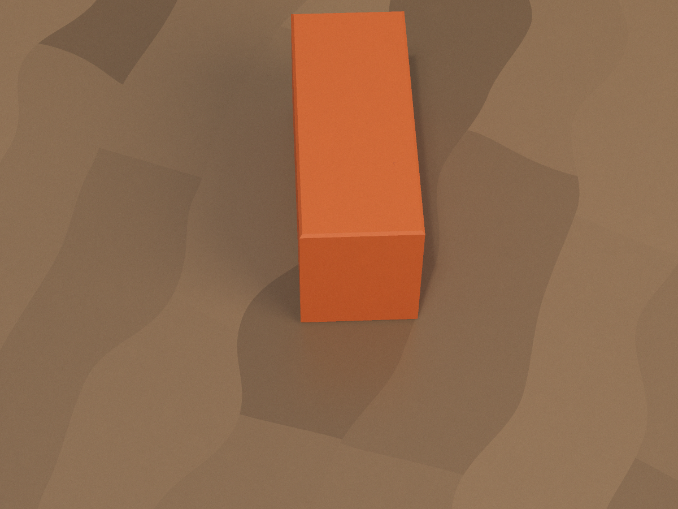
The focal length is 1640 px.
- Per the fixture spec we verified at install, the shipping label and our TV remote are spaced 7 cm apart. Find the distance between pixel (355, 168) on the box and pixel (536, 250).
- around 6.9 cm
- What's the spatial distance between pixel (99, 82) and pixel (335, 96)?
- around 9.6 cm
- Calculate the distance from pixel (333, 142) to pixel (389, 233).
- around 3.4 cm
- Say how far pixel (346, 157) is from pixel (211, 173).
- around 6.5 cm
